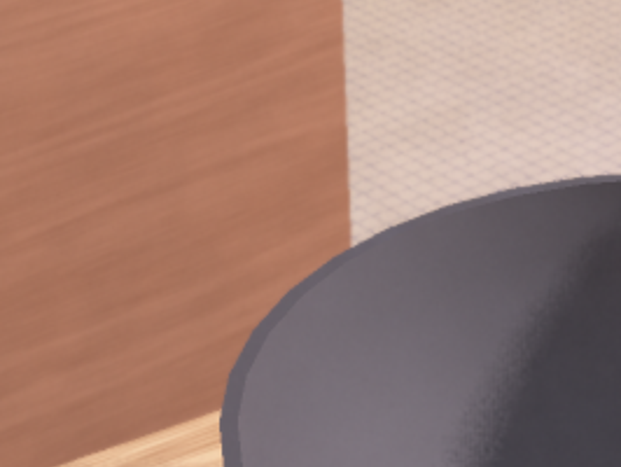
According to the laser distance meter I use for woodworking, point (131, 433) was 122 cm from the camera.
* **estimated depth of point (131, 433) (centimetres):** 122
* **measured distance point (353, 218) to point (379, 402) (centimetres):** 214
